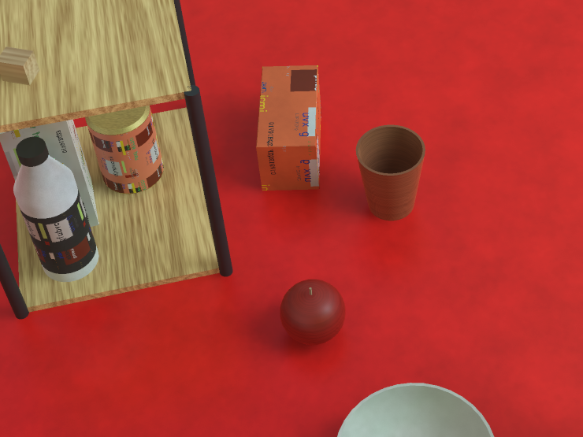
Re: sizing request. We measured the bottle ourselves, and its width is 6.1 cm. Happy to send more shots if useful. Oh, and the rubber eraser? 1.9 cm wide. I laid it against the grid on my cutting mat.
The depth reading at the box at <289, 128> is 131.3 cm.
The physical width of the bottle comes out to 6.1 cm.
